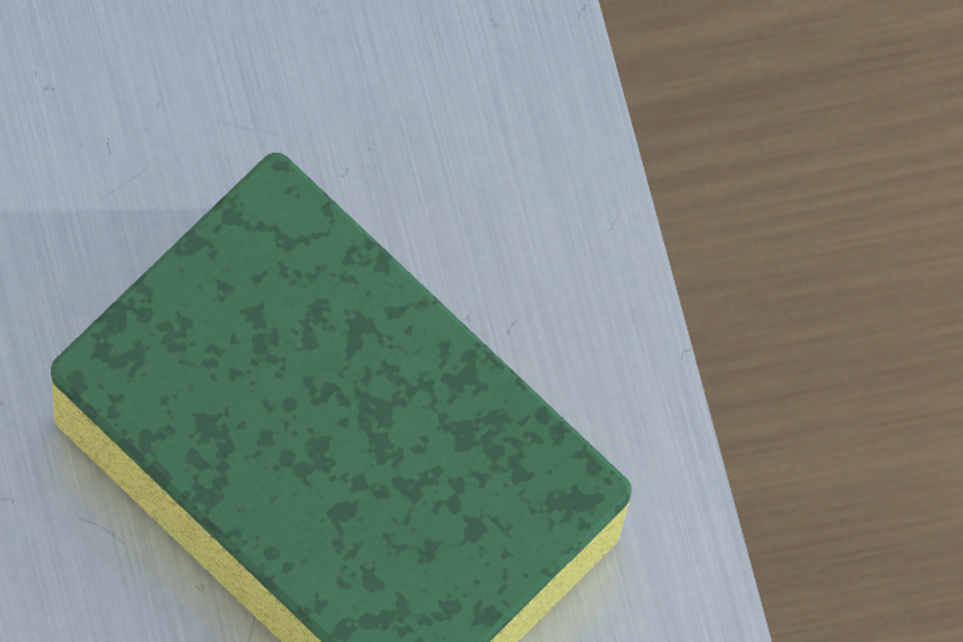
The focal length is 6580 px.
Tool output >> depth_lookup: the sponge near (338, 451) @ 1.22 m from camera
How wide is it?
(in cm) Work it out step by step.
Depth = 122.0 cm (from the question)
Edges: (215, 576), (460, 321)
Size in pixels = sqrt((460 - 215)**2 + (576 - 321)**2) = 354 px
Real size = depth * size in pixels / focal length = 122.0 * 354 / 6580 = 6.6 cm
